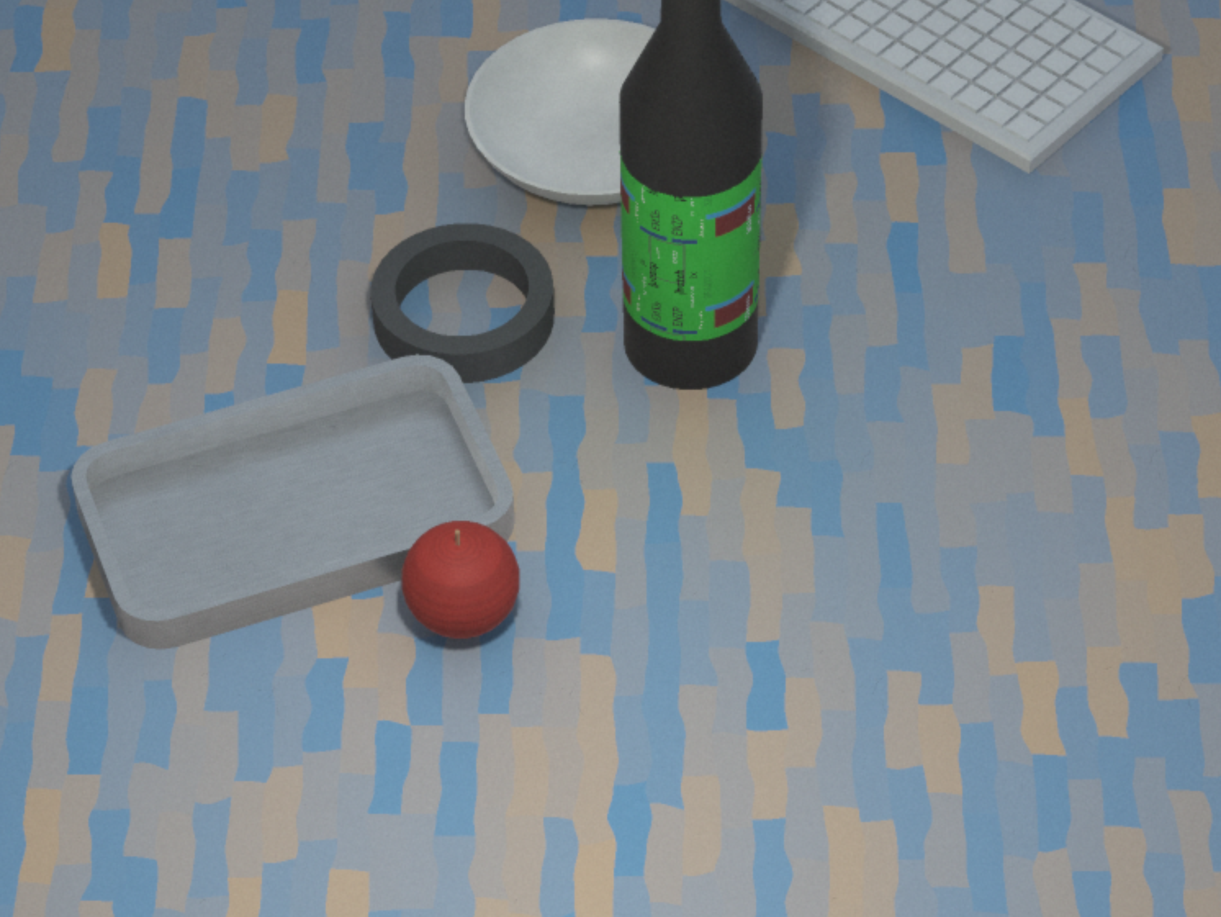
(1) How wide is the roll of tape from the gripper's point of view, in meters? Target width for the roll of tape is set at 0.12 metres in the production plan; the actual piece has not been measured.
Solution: around 0.1 metres
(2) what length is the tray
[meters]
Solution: around 0.22 metres
